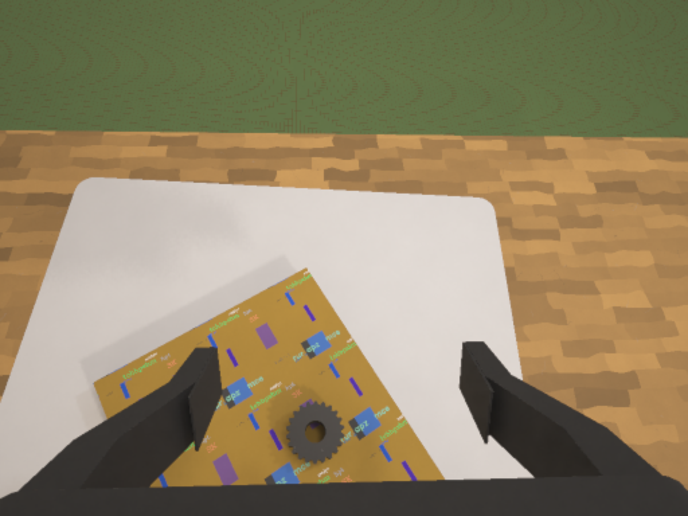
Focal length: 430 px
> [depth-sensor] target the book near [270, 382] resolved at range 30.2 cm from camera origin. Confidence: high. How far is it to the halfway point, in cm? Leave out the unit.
15.1
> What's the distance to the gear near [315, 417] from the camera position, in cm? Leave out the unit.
27.9
